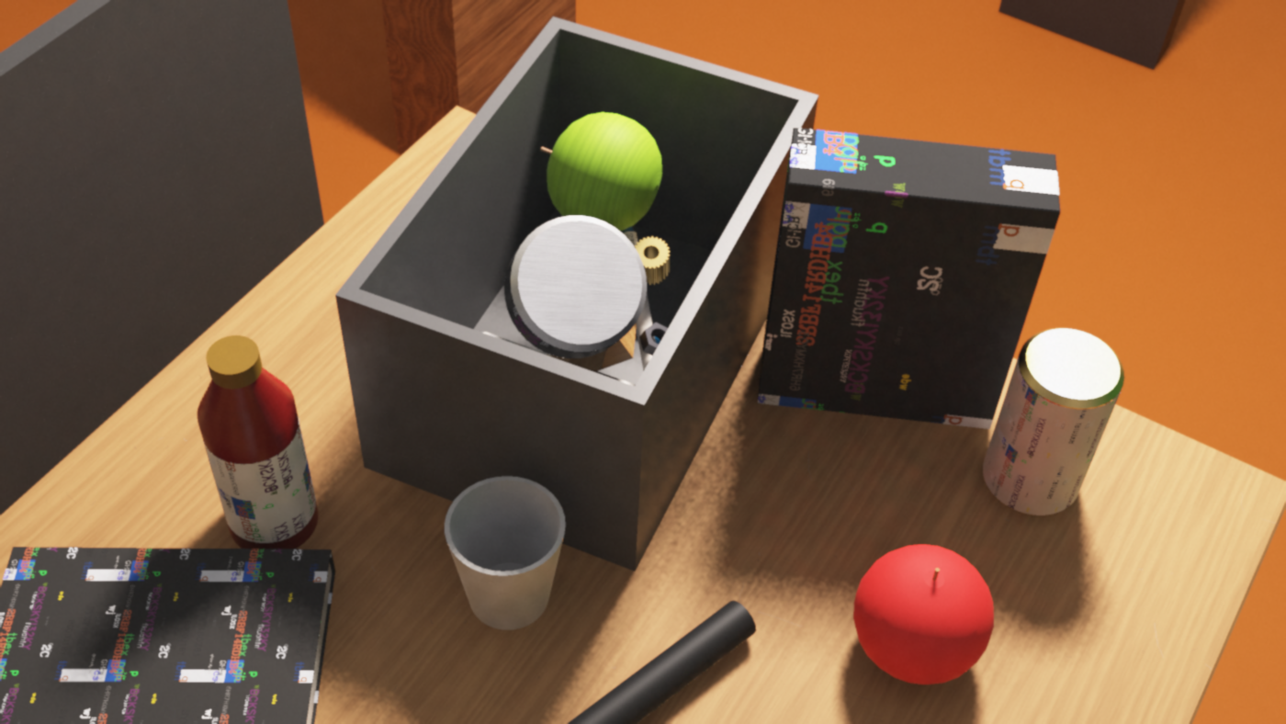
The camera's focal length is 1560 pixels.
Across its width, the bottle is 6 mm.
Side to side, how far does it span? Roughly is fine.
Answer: 6 mm can't be right. It looks like about 6 cm.
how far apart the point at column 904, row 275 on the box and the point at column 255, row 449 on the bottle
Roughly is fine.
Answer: ~41 cm
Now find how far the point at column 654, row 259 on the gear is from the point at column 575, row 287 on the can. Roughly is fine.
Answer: ~10 cm
